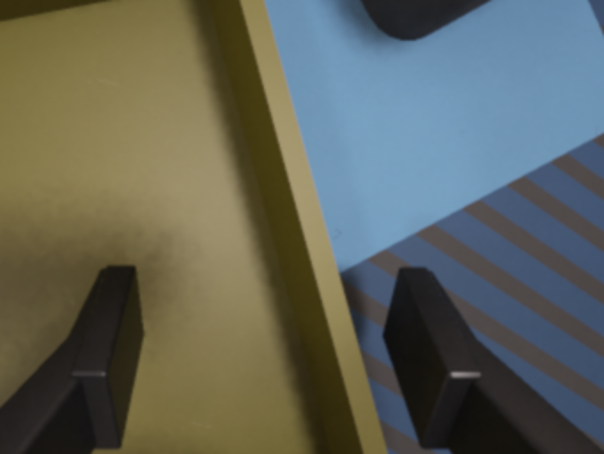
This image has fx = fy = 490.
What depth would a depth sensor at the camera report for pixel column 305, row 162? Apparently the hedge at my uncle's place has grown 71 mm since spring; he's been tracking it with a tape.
About 119 mm.
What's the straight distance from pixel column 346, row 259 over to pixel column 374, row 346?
About 31 mm.
